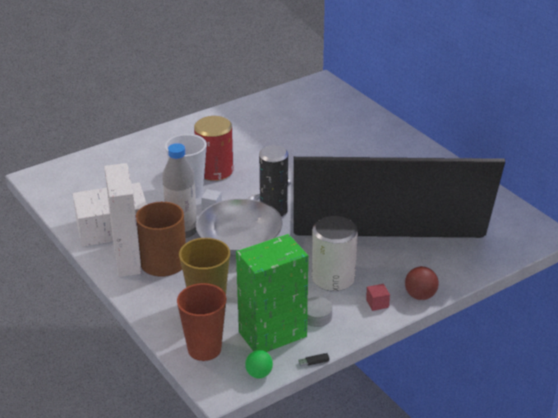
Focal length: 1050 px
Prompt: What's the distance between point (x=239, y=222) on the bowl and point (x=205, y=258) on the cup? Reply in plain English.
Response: A string stretched from point (x=239, y=222) on the bowl to point (x=205, y=258) on the cup would measure 21cm.

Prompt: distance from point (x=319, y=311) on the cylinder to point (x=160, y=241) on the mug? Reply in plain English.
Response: Measured point to point, point (x=319, y=311) on the cylinder and point (x=160, y=241) on the mug are 29cm apart.

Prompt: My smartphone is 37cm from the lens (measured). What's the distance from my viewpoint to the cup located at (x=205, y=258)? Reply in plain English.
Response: The distance from the camera to the cup located at (x=205, y=258) is 174cm.

